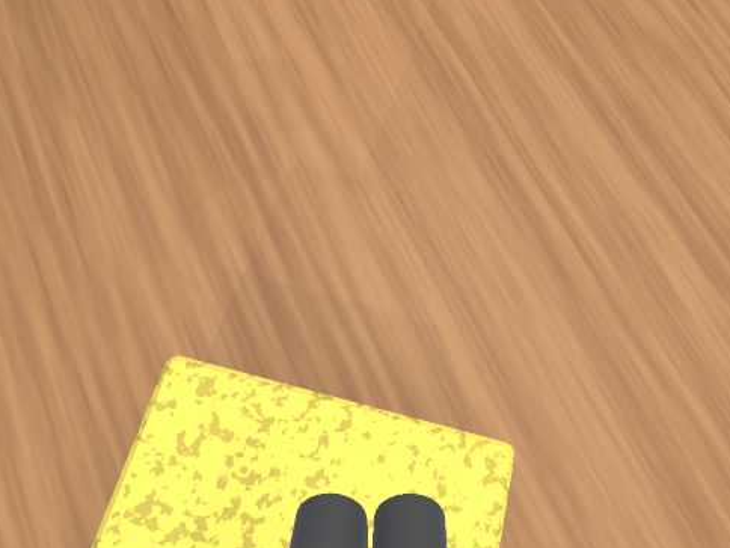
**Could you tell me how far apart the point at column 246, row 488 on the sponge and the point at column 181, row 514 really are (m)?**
0.018

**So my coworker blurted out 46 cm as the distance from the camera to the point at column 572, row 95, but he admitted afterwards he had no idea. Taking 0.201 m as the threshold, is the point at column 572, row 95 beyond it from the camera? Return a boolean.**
True

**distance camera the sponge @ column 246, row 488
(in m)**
0.172

